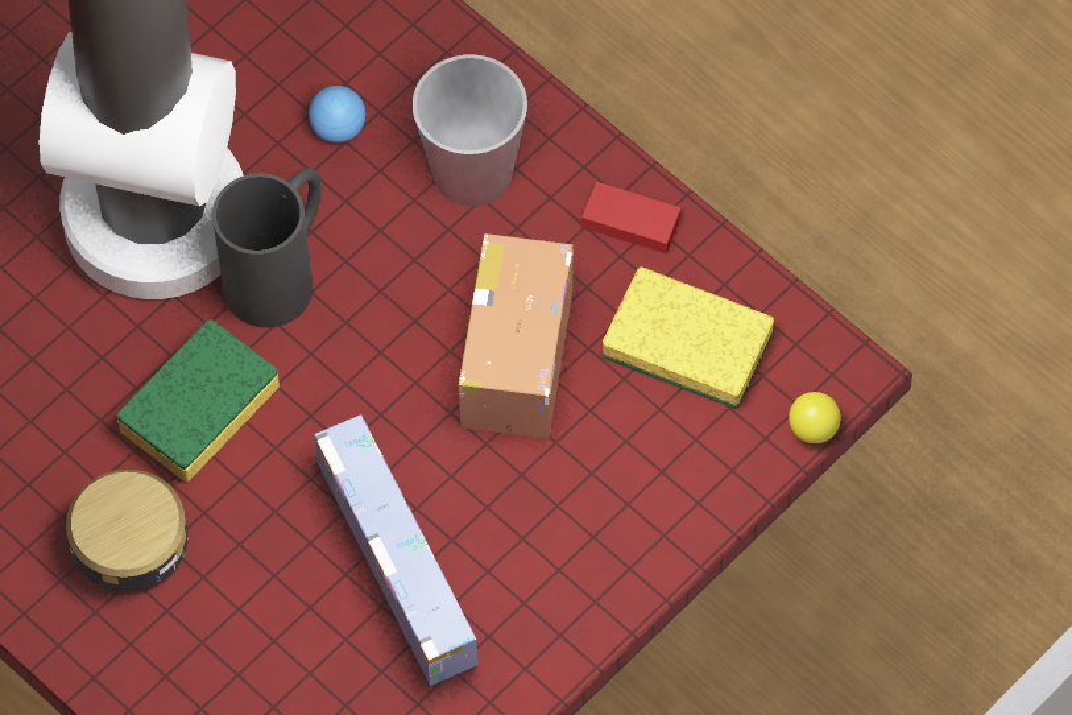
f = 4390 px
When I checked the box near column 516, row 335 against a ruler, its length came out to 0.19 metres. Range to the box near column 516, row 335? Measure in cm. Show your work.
Actual span = 19.0 cm (from the question)
Edge pixels: (500, 431), (531, 240)
Span in pixels = √((531 - 500)² + (431 - 240)²) = 193 px
Distance = focal length · actual span / span in pixels = 4390 · 19.0 / 193 = 432.2 cm
